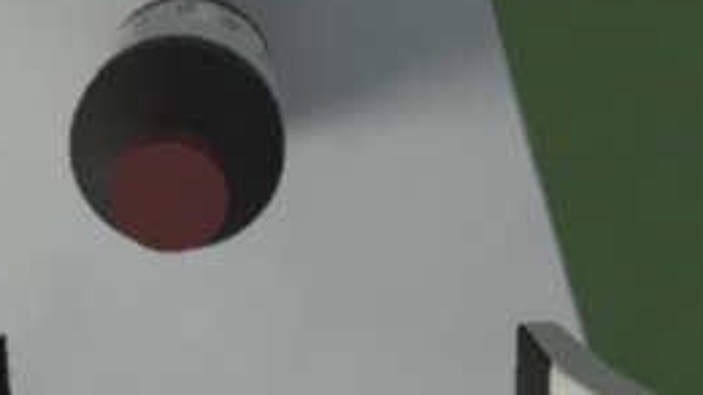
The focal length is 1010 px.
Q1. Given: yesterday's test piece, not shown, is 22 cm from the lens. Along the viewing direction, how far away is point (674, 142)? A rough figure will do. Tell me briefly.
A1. The range from the camera to point (674, 142) is 108 cm.

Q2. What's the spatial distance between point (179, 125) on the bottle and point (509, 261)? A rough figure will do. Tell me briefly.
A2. Measured in 3D, the distance from point (179, 125) on the bottle to point (509, 261) is 19 cm.

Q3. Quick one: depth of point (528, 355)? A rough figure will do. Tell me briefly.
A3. The range from the camera to point (528, 355) is 15 cm.

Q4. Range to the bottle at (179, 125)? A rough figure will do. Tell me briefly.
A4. The bottle at (179, 125) has a depth from the camera of 27 cm.

